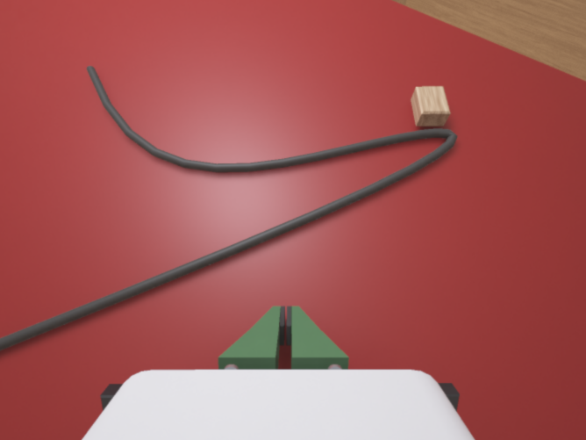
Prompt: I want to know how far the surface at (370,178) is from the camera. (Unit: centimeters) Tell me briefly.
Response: 19.6 cm, roughly.

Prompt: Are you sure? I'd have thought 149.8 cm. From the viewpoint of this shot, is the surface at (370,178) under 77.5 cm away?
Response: yes

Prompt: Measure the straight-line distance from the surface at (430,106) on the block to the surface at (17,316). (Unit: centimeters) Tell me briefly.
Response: Looks like 29.1 cm.

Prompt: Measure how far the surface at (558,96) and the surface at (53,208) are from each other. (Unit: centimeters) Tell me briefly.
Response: roughly 37.8 cm

